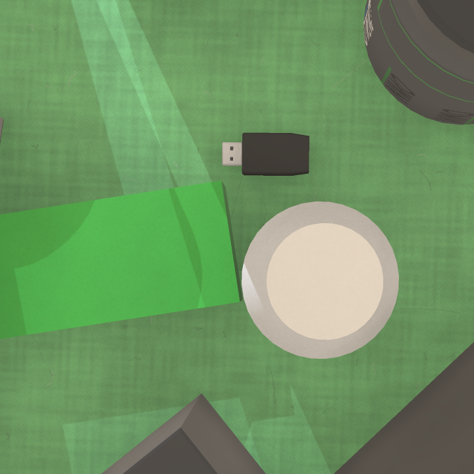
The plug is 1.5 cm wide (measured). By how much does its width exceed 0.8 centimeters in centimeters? That comes to 0.7 centimeters.
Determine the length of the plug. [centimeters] The span of the plug along its longest direction is 3.1 centimeters.
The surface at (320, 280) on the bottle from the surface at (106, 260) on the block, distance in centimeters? Between the surface at (320, 280) on the bottle and the surface at (106, 260) on the block, the distance is 11 centimeters.
